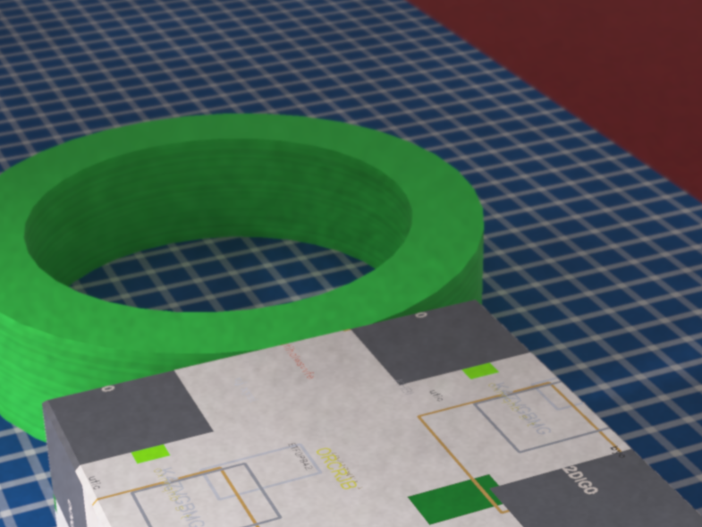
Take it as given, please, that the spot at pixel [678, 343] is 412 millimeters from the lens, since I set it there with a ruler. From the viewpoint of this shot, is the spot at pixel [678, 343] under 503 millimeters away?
Yes
